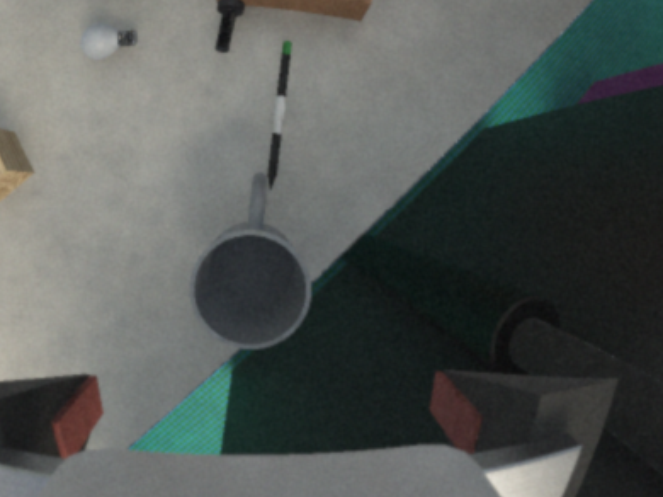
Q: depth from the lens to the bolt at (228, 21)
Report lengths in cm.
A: 28.5 centimetres
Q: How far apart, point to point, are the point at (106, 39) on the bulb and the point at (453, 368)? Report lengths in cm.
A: 52.6 centimetres
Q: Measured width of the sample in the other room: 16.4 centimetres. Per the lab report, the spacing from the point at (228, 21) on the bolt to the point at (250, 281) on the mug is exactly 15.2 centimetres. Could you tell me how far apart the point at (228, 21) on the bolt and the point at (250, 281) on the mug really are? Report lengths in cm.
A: 15.2 centimetres
